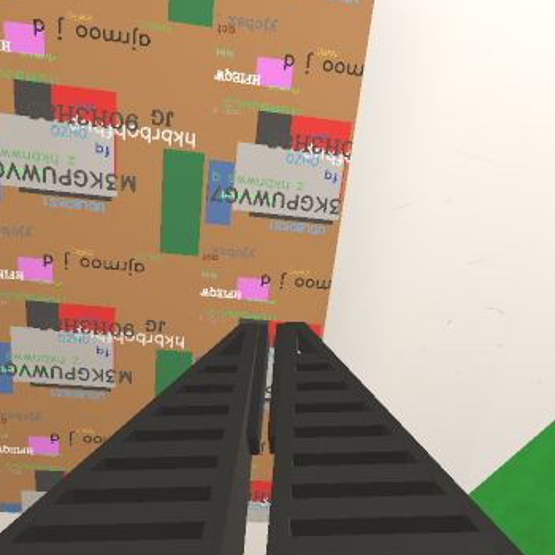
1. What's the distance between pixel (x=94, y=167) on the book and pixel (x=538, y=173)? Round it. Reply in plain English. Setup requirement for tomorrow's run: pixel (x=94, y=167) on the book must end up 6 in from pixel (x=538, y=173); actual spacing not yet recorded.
Around 7 in.
